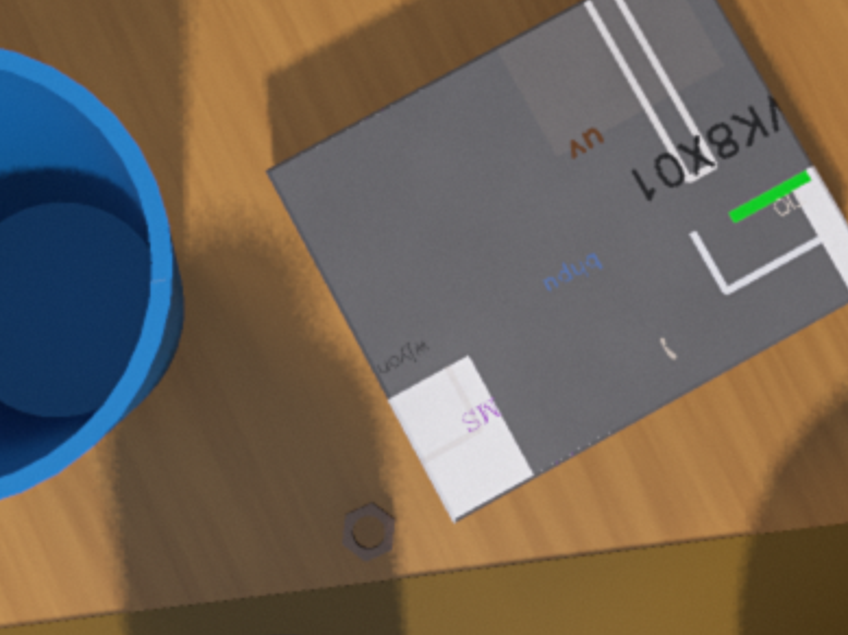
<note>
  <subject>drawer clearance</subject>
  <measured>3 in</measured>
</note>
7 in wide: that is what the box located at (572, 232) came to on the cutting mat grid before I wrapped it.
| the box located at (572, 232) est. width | 7 in |
